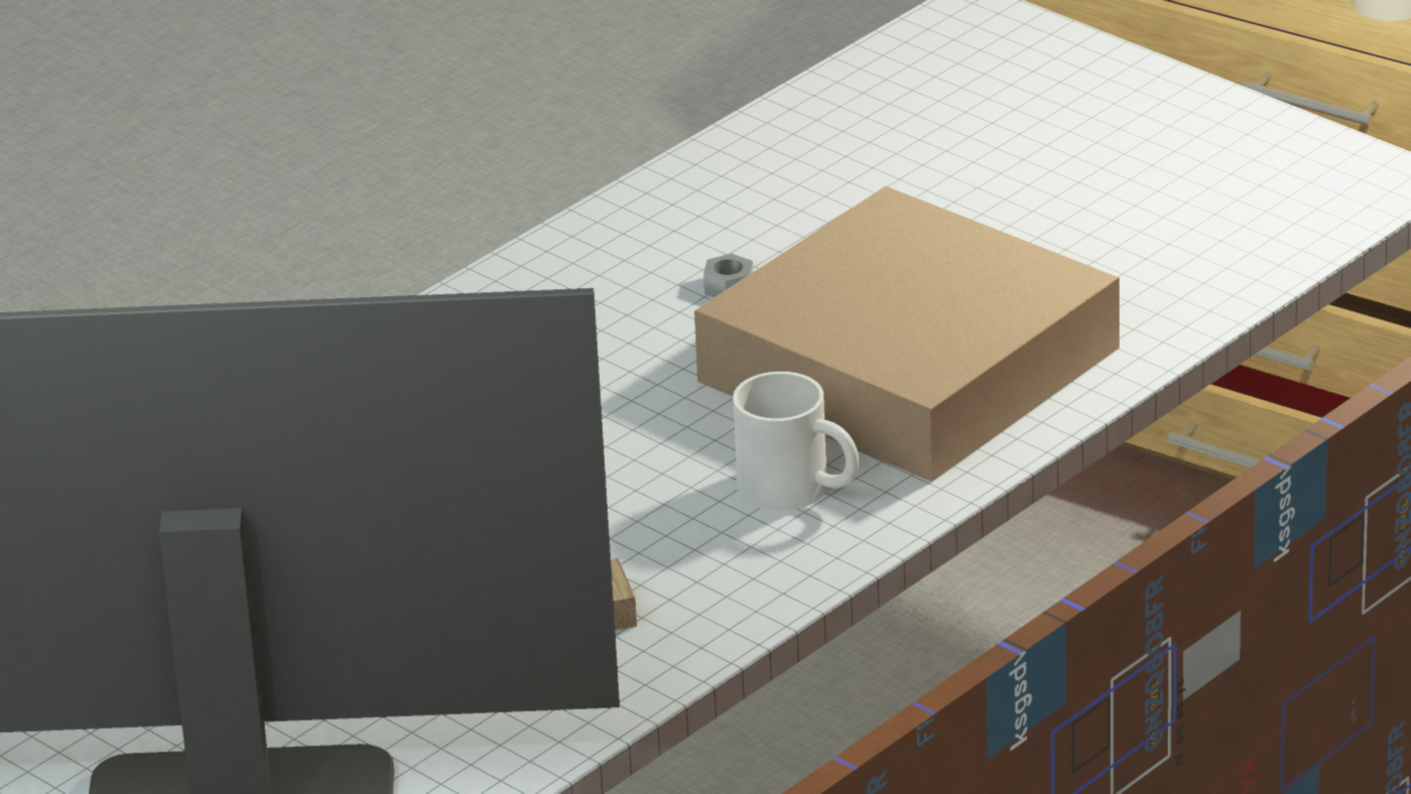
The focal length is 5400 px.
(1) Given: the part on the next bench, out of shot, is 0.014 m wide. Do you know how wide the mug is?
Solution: roughly 0.09 m
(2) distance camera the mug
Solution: I'd say 4.14 m.
